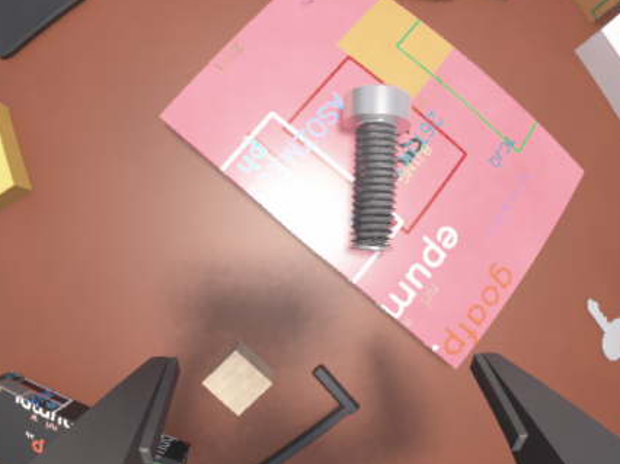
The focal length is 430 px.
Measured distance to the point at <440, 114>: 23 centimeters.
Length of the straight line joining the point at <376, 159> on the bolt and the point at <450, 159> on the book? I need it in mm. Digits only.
57

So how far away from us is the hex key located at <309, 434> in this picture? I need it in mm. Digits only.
223

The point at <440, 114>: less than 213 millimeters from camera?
no

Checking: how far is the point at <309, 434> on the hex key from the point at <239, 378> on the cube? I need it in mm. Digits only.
57

